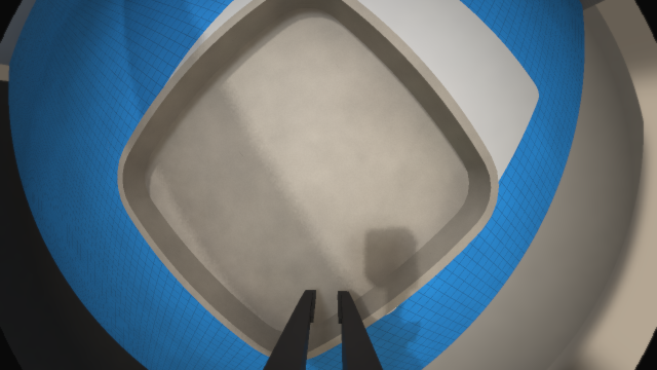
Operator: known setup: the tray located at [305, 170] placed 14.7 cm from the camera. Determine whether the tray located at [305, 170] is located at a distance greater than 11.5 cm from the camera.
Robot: Yes.
